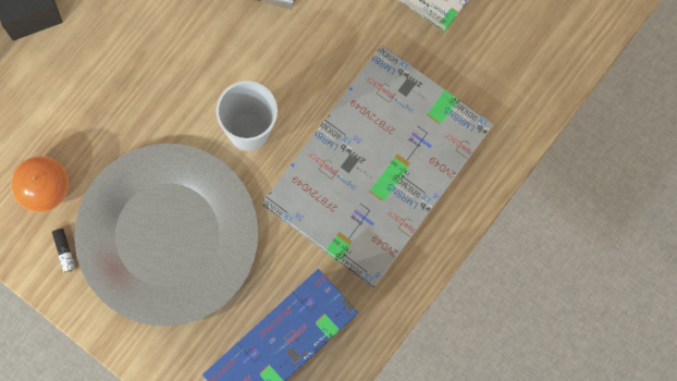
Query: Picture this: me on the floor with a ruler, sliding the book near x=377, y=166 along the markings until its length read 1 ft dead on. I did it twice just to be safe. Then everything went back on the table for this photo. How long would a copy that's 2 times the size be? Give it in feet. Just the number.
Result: 2
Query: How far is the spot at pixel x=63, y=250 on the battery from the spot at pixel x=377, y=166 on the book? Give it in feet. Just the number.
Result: 1.6
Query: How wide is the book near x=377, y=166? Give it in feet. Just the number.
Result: 0.7
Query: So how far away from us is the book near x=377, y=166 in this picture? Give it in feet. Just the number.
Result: 6.2
